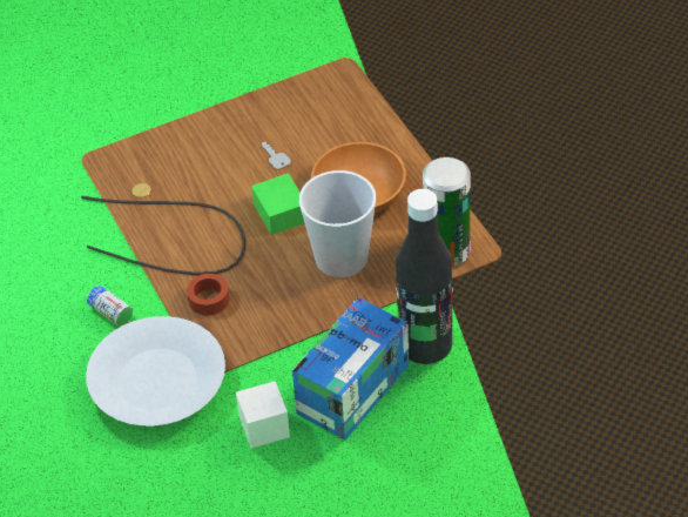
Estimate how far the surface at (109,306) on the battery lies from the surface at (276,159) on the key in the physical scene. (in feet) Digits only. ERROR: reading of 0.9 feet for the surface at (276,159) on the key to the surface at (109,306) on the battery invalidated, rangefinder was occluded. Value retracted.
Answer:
1
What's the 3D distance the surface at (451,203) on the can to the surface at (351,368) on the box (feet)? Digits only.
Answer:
0.8
